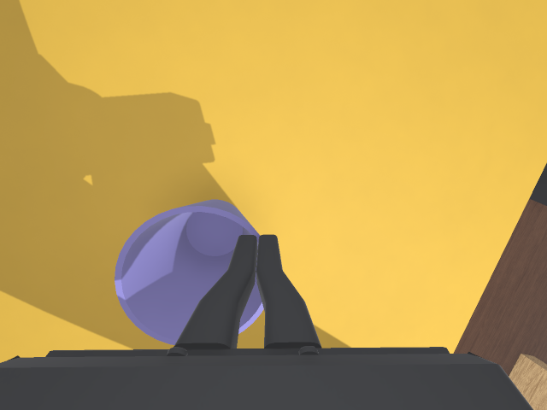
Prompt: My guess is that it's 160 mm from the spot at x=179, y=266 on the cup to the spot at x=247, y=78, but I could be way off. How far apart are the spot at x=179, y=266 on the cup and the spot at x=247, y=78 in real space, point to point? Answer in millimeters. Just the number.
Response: 161

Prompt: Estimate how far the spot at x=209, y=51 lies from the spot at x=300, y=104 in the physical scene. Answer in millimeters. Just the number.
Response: 84

